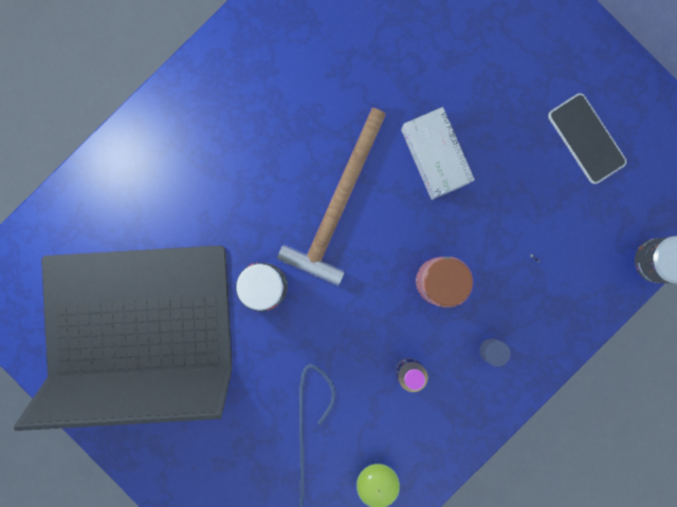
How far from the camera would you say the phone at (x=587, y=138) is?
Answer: 165 cm.
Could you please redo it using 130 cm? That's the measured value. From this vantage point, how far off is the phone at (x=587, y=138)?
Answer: 130 cm.
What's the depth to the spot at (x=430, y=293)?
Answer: 119 cm.
